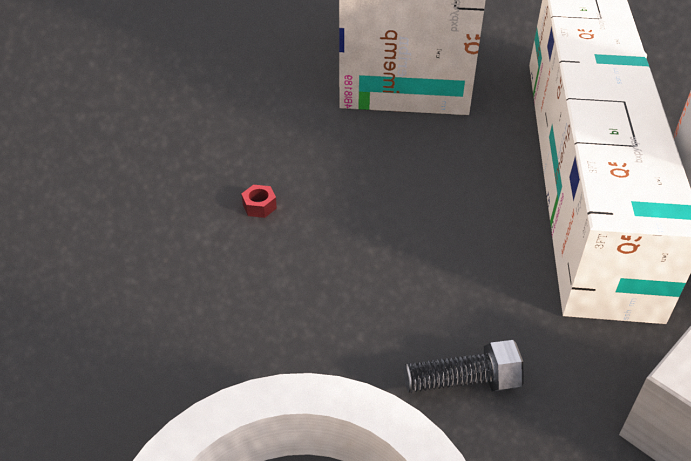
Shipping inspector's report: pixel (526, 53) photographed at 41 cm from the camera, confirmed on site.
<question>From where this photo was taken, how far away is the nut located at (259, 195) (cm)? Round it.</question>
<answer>32 cm</answer>
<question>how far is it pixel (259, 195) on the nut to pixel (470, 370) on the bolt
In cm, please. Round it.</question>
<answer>12 cm</answer>
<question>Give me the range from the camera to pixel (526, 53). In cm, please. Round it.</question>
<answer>41 cm</answer>
